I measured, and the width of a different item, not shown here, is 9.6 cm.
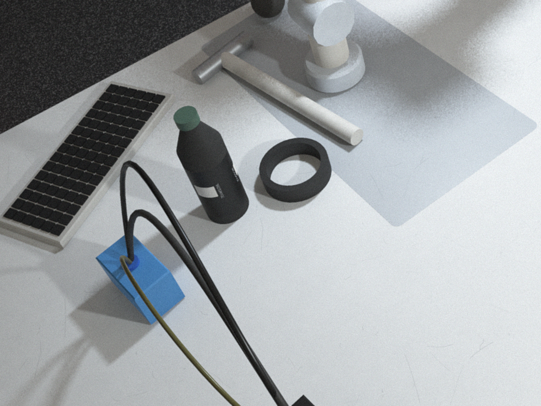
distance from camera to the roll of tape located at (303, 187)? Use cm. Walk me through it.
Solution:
True span: about 9.4 cm
Endpoints: (262, 181), (328, 159)
Apparent span = sqrt((328 - 262)^2 + (181 - 159)^2) = 70 px
Focal length: about 850 px
Depth = focal length * true span / apparent span = 850 * 9.4 / 70 = 114.1 cm
